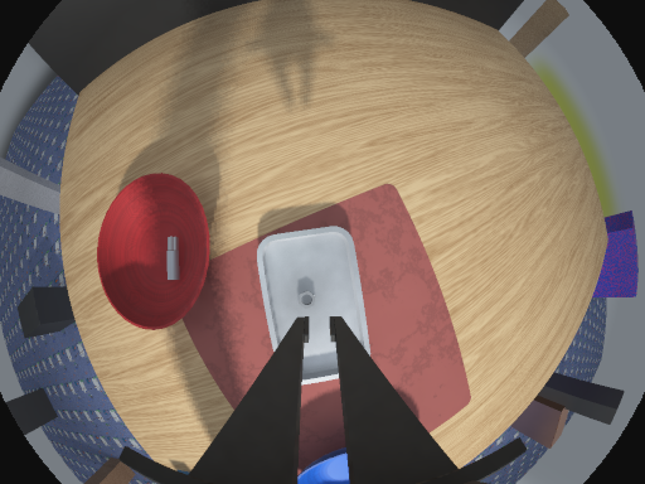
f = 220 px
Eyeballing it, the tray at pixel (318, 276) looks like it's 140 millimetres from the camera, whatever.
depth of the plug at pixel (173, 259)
200 millimetres
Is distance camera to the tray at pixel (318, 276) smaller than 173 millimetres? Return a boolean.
false
